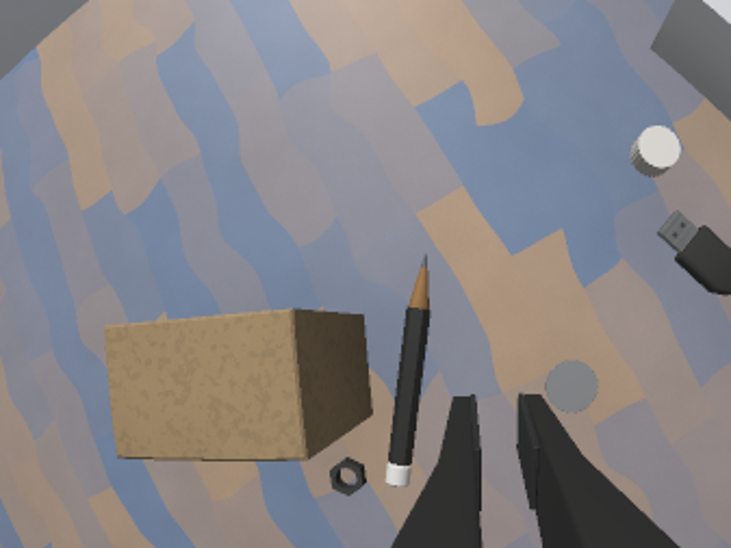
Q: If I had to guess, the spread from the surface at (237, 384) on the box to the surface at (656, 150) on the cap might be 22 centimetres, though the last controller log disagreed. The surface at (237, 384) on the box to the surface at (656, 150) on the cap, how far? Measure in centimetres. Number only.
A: 16.7
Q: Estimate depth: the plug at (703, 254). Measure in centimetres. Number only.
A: 18.9
